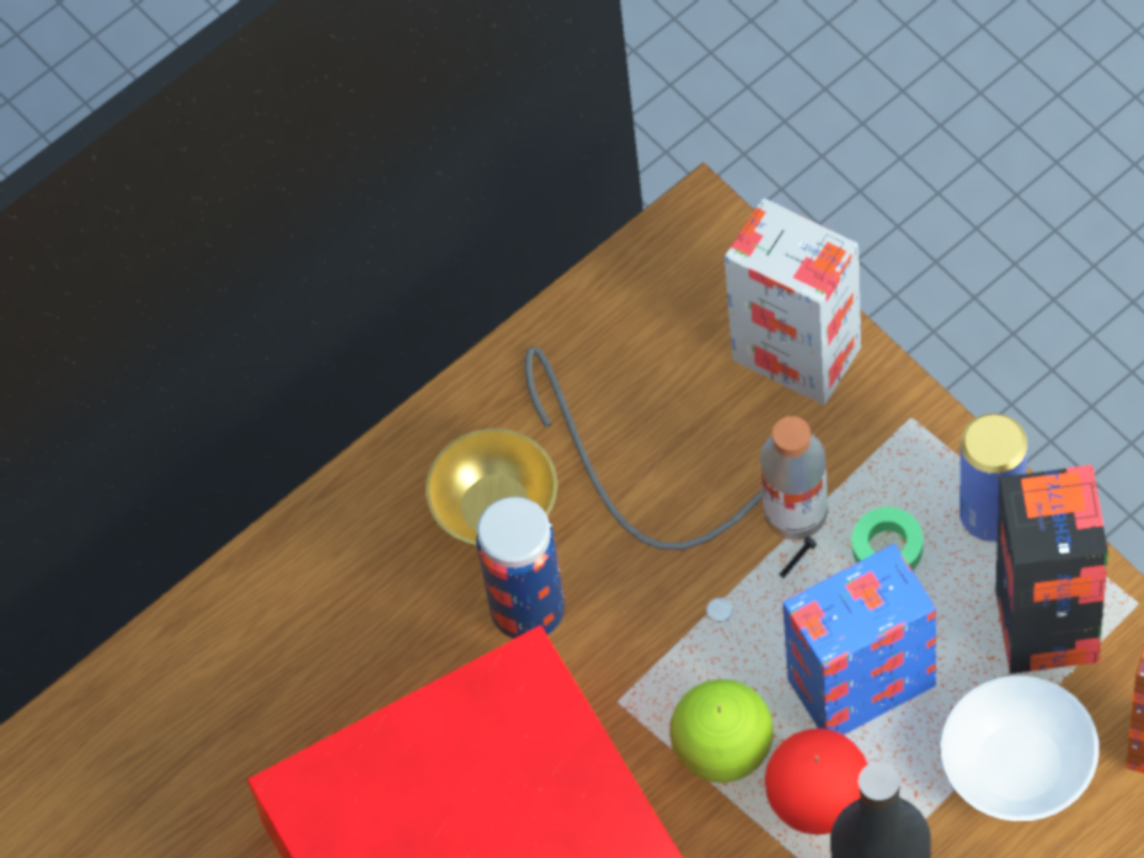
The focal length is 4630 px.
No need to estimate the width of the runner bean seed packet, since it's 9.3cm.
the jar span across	6cm
